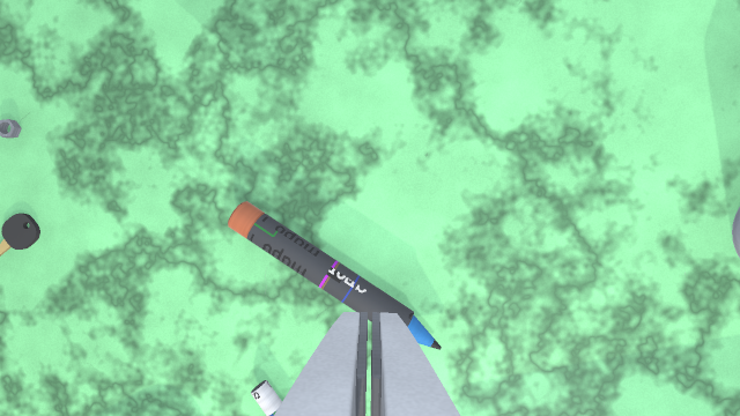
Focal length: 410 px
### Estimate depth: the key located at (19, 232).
Looks like 238 millimetres.

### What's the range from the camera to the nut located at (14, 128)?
That's 235 millimetres.

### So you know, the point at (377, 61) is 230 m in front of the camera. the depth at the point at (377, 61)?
That 230 m doesn't fit this picture. I'd estimate 229 millimetres.

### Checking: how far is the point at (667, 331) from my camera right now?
That's 223 millimetres.

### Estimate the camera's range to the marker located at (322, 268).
Looks like 215 millimetres.

